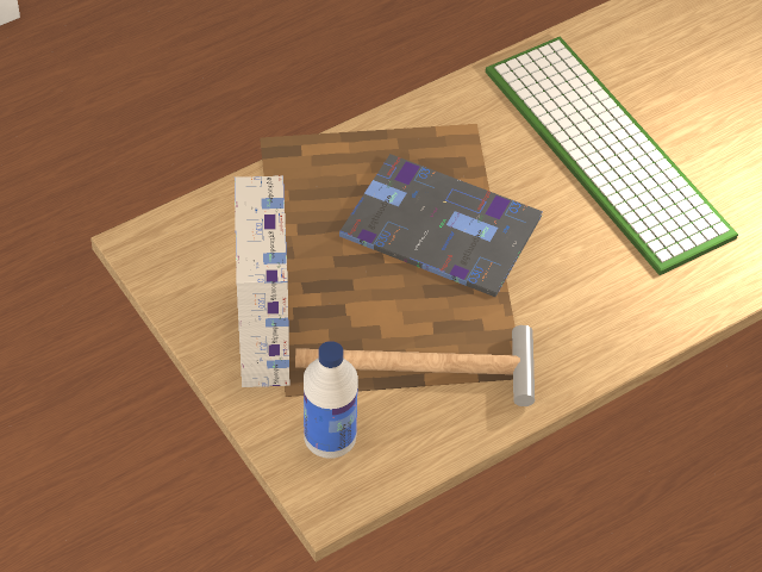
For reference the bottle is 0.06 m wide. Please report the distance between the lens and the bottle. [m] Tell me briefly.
2.29 m from the camera.
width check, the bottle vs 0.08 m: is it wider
No
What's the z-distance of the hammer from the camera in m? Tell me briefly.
It's 2.44 m away.
